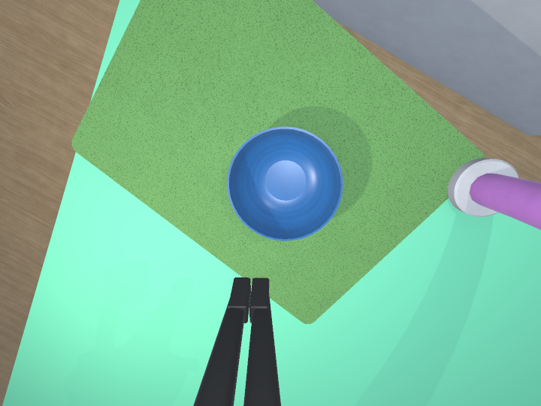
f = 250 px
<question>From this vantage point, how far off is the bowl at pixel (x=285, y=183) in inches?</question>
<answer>17 in</answer>
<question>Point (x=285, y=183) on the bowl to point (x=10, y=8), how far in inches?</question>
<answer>60 in</answer>
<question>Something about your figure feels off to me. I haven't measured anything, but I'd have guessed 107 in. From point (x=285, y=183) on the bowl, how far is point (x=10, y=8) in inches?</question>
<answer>60 in</answer>
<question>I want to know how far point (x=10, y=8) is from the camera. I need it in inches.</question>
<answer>42 in</answer>
